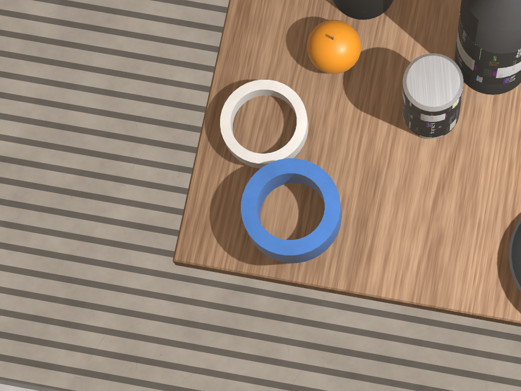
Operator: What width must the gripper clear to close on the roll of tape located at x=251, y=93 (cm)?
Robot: 10 cm
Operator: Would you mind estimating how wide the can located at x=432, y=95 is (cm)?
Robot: 6 cm
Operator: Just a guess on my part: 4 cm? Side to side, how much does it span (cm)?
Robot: 6 cm
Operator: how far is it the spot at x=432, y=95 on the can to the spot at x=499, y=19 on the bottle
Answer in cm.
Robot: 14 cm
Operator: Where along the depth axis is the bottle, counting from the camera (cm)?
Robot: 154 cm
